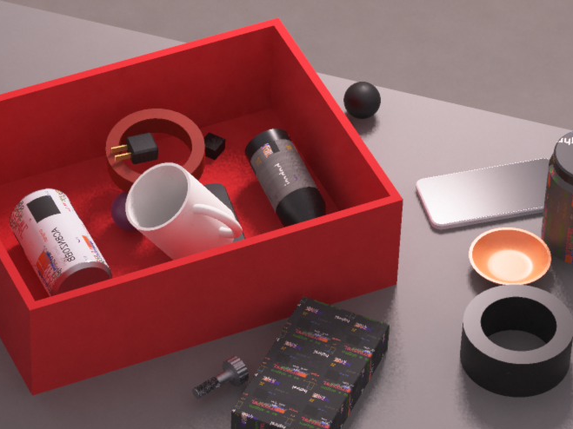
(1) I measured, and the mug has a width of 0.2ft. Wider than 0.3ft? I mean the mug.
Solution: No.
